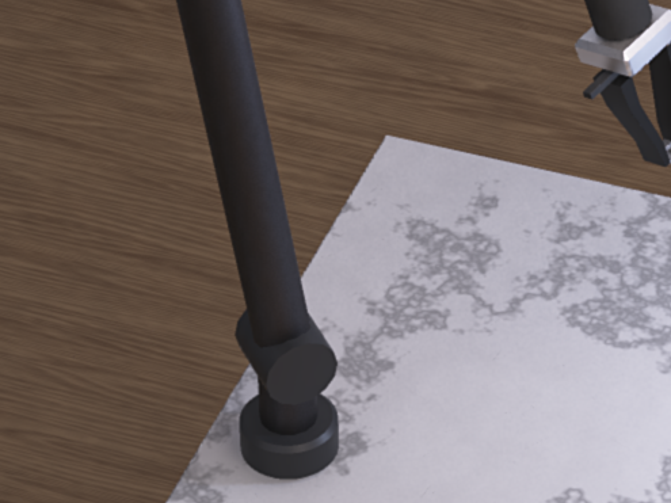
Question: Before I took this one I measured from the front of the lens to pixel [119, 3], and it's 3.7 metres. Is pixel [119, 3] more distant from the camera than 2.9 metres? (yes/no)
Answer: yes

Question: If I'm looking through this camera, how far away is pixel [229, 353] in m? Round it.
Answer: 3.3 metres from the camera.

